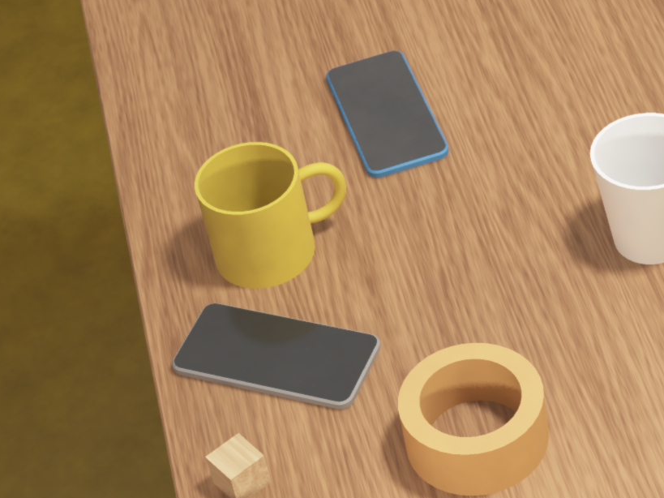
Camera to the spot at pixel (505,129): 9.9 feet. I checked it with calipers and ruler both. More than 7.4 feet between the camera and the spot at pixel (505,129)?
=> yes
